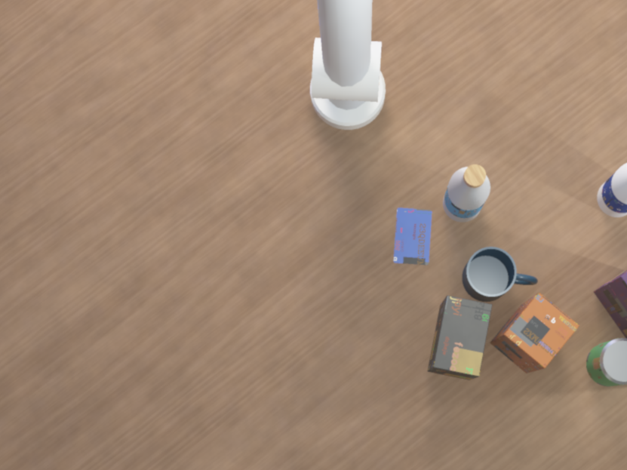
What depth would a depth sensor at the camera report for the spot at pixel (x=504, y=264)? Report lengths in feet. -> 6.4 ft
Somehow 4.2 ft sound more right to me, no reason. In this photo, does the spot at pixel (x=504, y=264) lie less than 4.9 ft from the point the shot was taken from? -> No
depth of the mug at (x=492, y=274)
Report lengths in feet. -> 6.4 ft
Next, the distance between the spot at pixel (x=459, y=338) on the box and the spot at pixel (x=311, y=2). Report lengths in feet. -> 2 ft
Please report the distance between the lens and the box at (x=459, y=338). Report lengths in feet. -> 5.8 ft
